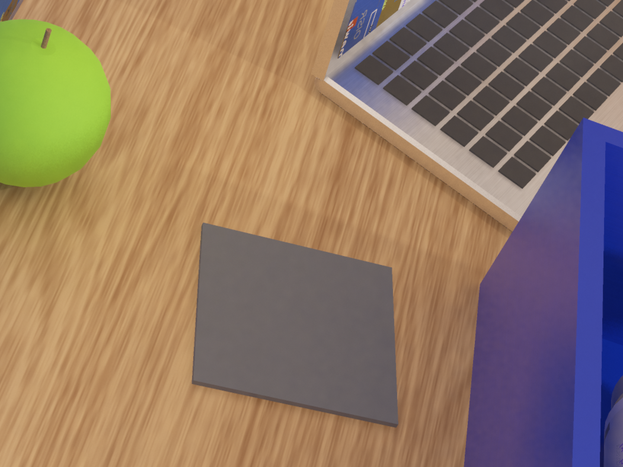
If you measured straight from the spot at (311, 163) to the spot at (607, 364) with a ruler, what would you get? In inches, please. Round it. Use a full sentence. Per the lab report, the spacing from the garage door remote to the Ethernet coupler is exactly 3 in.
The segment joining the spot at (311, 163) and the spot at (607, 364) has a length of 7 in.
